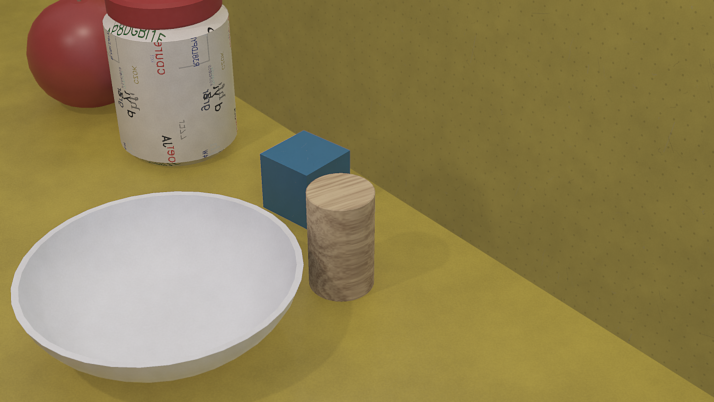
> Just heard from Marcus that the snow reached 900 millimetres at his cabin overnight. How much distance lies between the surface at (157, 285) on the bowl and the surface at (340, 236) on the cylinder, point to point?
about 97 millimetres
